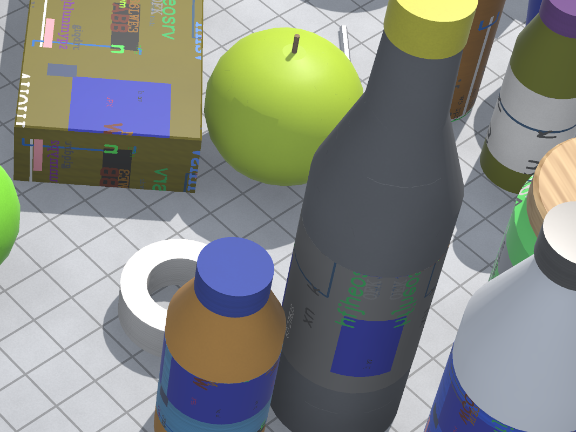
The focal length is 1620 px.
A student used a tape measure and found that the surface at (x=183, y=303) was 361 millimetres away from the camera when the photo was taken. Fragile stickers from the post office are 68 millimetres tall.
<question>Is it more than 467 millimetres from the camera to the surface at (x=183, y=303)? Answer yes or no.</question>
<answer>No</answer>
